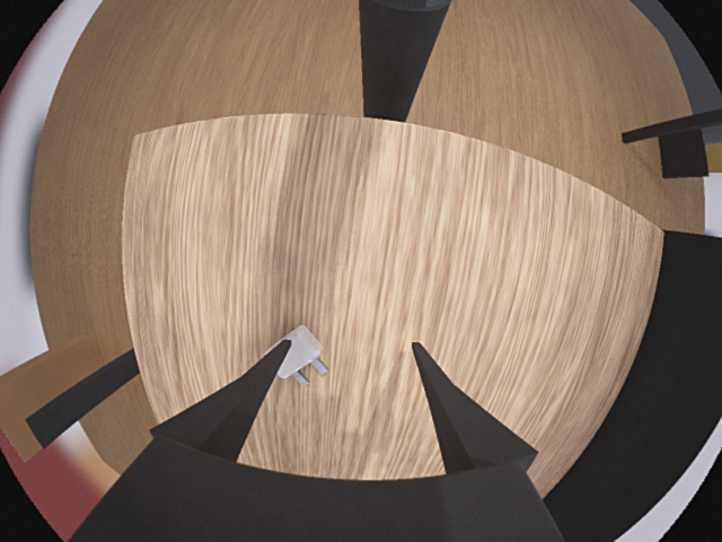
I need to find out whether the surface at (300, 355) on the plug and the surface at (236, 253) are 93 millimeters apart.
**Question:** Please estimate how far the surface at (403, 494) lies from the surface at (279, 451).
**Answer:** I'd say 264 millimeters.

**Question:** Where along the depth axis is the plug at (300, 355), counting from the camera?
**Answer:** Looks like 178 millimeters.

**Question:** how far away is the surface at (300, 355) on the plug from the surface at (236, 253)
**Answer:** Roughly 95 millimeters.

